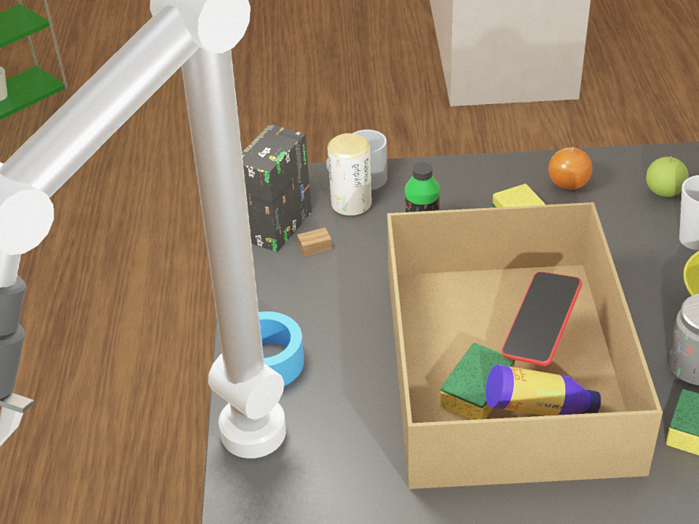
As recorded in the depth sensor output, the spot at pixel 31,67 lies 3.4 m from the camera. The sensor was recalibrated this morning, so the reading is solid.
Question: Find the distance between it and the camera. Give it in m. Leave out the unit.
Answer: 3.4

